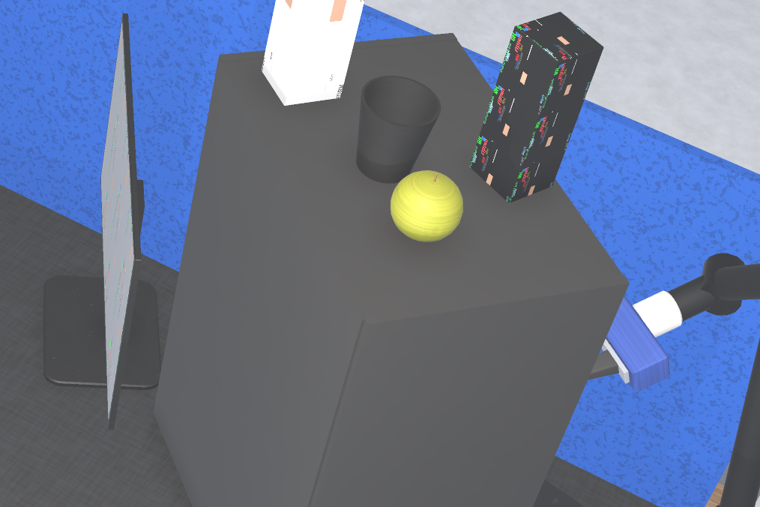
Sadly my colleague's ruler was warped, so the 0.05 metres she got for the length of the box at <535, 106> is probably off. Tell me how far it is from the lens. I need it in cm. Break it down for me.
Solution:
True span ≈ 21.0 cm
Edges: (500, 195), (566, 17)
Span in pixels = √((566 - 500)² + (195 - 17)²) = 190 px
Focal length ≈ 1720 px
Distance from the camera = focal length · true span / span in pixels = 1720 · 21.0 / 190 = 190.1 cm
